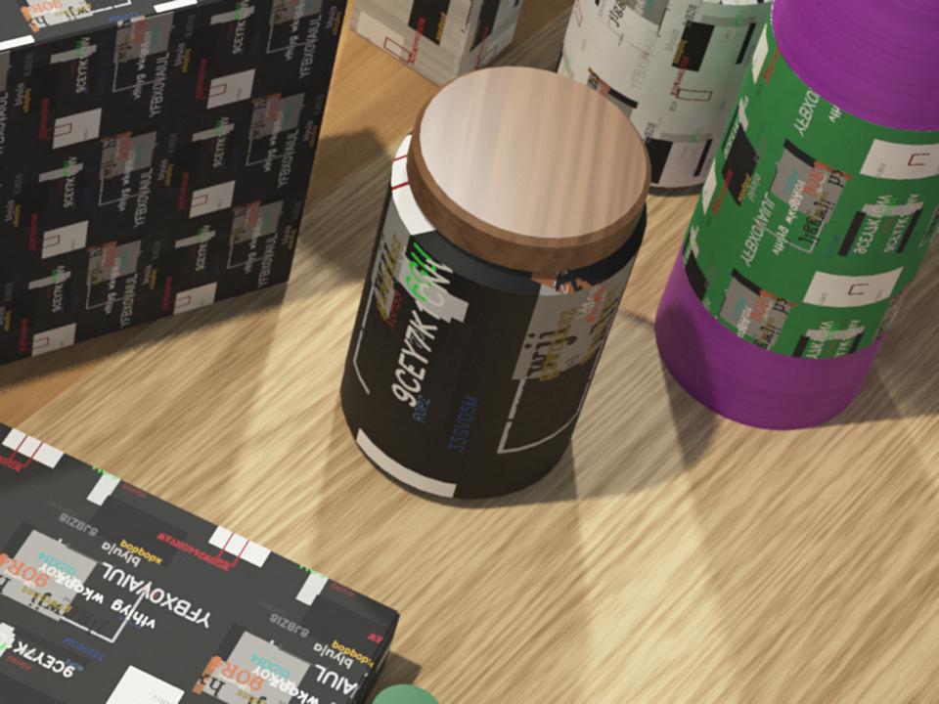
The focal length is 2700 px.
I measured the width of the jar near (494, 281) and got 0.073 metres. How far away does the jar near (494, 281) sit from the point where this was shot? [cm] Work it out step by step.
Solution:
Actual size = 7.3 cm (as stated)
Endpoints: (374, 243), (612, 322)
Size in pixels = sqrt((612 - 374)^2 + (322 - 243)^2) = 251 px
Distance = focal length * actual size / size in pixels = 2700 * 7.3 / 251 = 78.5 cm
